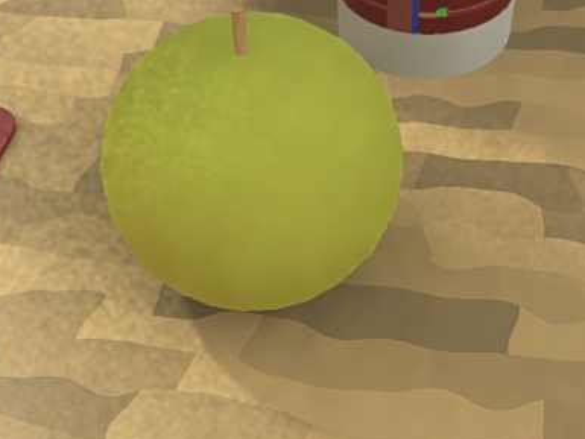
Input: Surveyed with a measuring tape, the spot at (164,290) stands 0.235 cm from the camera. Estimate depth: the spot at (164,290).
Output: I think there's been a mix-up: it looks like 0.235 m, not 0.235 cm.
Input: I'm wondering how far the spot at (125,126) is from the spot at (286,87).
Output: 0.033 m.
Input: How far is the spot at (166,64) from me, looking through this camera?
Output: 0.201 m.
